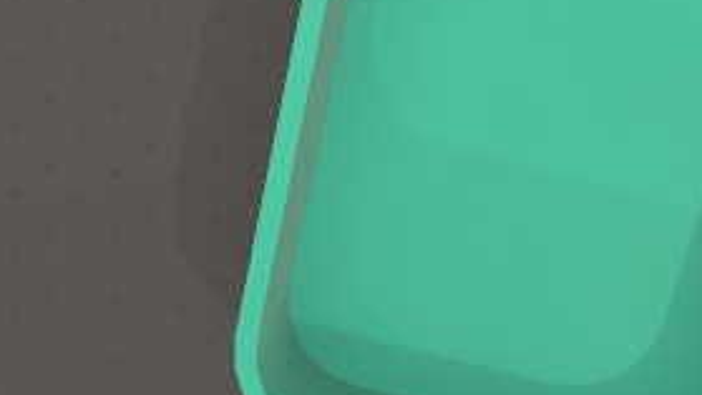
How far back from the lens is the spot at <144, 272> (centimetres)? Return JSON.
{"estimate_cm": 43.4}
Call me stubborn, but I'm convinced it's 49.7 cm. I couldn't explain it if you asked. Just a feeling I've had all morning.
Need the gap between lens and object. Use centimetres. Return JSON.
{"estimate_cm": 43.4}
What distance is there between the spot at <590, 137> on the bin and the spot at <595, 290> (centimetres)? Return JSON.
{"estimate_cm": 5.6}
